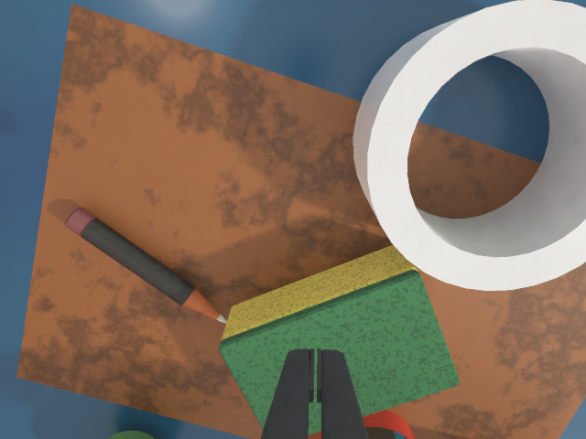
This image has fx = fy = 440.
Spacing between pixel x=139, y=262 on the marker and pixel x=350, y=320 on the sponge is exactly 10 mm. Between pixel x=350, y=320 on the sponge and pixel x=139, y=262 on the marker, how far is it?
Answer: That 10 mm doesn't fit this picture. I'd estimate 10 centimeters.
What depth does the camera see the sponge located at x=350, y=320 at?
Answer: 19 centimeters
